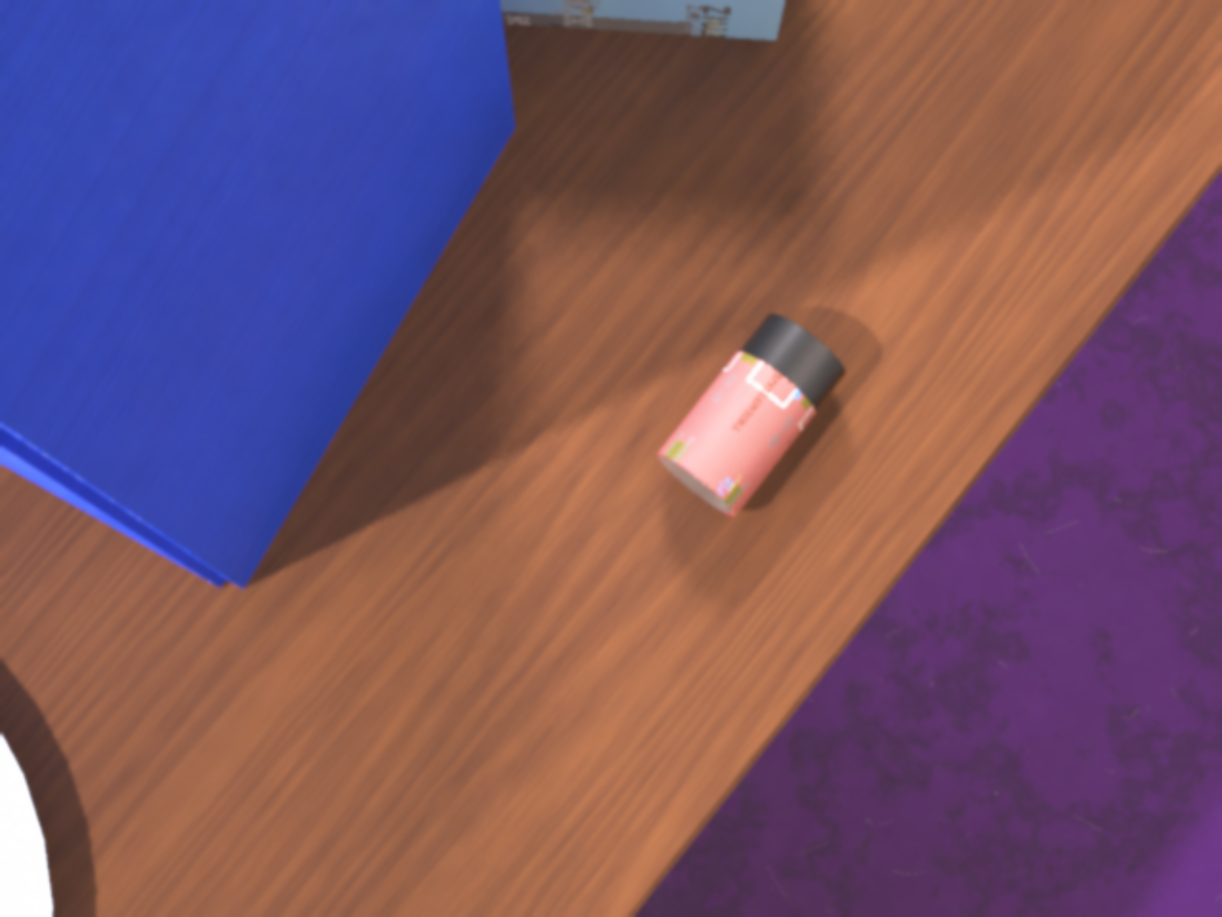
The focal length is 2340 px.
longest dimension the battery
65 mm

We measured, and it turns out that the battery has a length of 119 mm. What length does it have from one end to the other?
119 mm

